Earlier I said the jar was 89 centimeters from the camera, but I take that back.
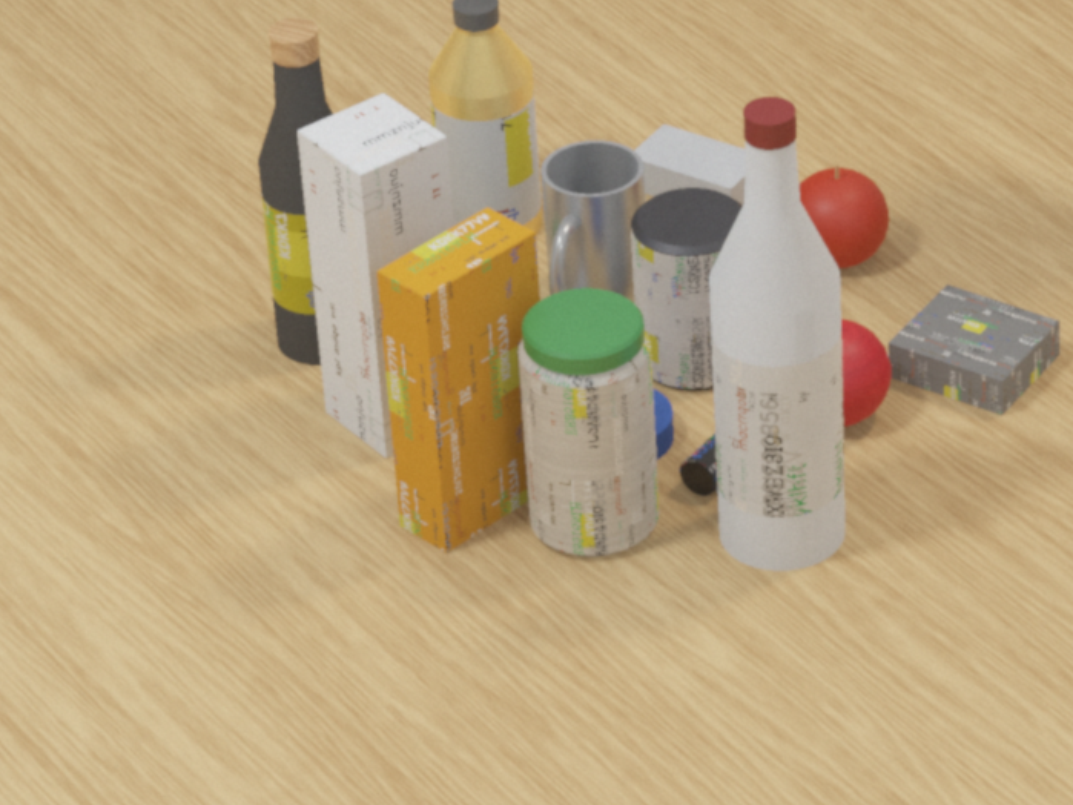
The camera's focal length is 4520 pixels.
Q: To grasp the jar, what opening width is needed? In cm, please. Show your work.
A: Distance ≈ 266.7 cm
Opposite edges: (523, 425), (652, 419)
Span in pixels = sqrt((652 - 523)^2 + (425 - 419)^2) = 129 px
True span = distance * span in pixels / focal length = 266.7 * 129 / 4520 = 7.6 cm
